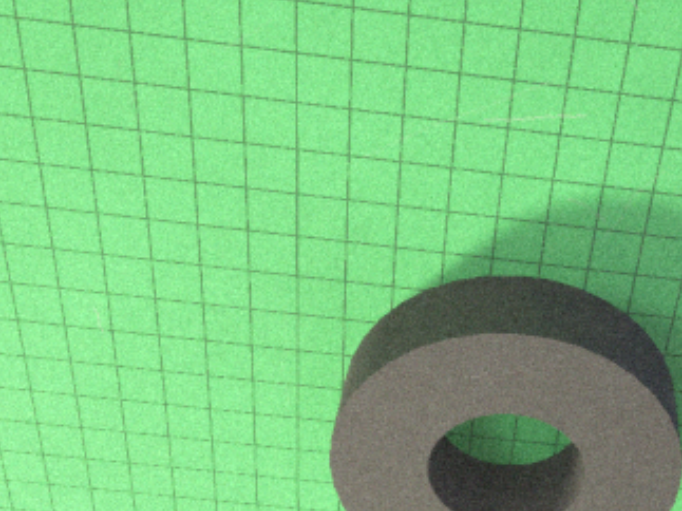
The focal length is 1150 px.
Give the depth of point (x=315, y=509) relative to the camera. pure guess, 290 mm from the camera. Close to 270 mm.
